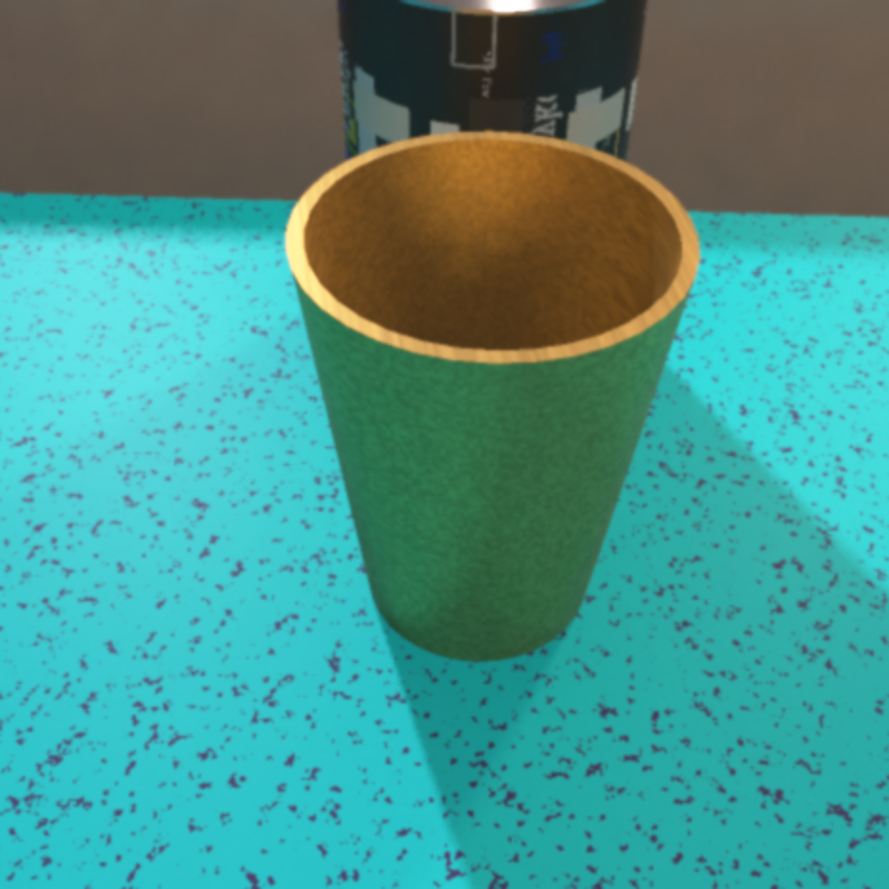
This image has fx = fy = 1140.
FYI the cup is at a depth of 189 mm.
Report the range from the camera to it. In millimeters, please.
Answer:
189 mm
